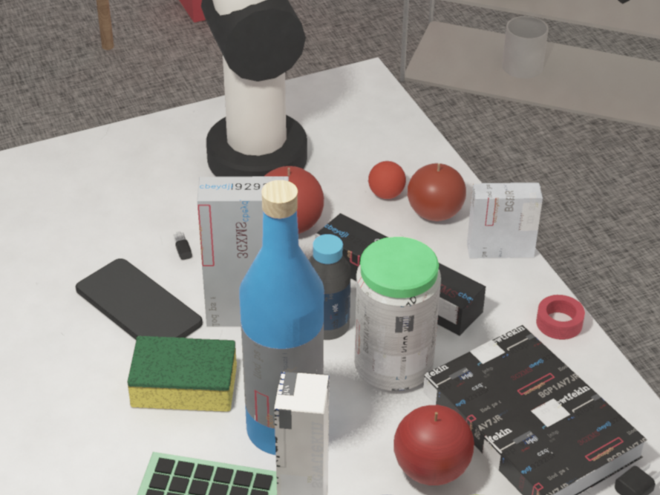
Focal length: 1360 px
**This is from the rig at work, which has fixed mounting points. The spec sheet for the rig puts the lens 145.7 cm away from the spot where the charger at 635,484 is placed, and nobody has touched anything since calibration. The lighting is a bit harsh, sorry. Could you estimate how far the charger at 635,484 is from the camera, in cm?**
145.7 cm

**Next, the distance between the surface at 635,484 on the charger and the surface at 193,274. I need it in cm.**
60.7 cm

